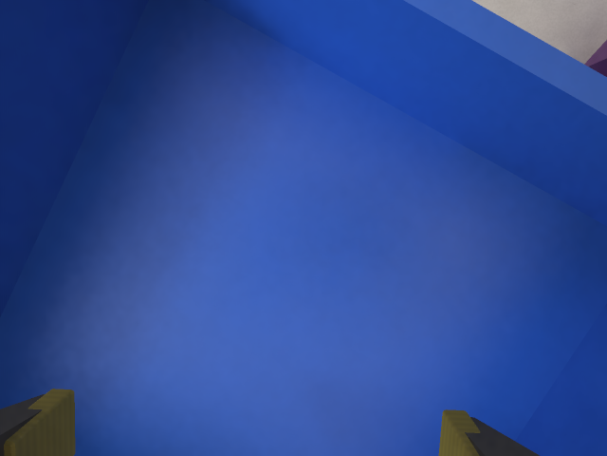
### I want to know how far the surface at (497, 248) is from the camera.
16.5 centimeters.

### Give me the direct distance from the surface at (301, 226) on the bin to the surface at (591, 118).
10.5 centimeters.

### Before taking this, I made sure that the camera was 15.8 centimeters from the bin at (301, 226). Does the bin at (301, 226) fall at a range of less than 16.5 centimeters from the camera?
Yes.

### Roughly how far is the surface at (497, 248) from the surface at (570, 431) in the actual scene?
6.9 centimeters.

